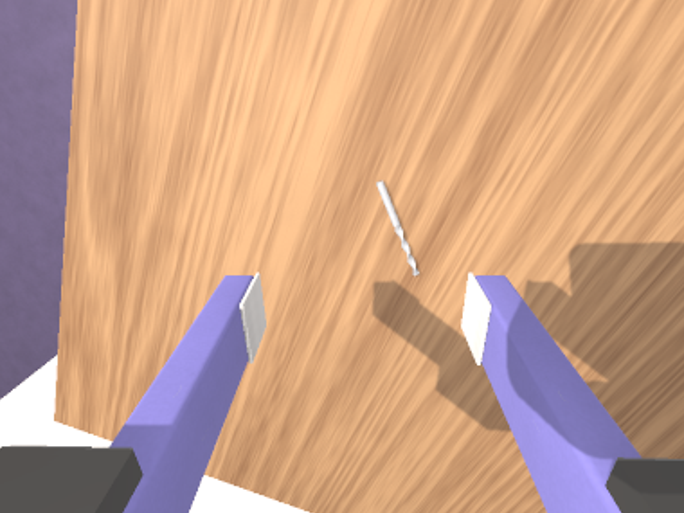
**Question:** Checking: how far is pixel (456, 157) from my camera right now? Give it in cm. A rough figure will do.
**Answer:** 15

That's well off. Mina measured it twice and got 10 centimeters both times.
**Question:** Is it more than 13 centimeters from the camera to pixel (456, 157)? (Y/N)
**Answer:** N

